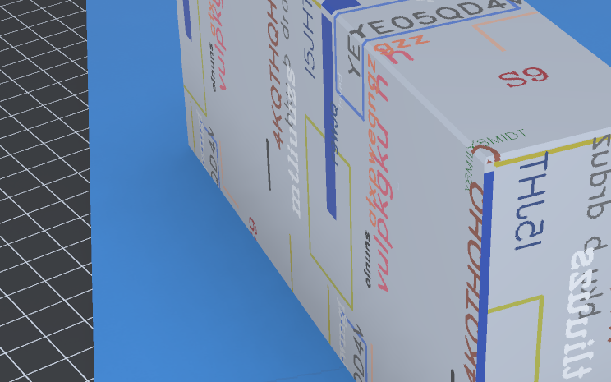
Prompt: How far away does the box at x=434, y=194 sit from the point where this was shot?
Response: About 26.5 cm.

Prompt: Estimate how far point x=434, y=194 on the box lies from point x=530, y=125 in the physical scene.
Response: About 2.3 cm.

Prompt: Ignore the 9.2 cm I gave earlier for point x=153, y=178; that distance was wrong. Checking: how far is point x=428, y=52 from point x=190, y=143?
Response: About 15.2 cm.

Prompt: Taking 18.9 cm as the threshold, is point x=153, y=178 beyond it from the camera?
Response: Yep.

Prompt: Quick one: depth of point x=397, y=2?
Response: About 29.6 cm.

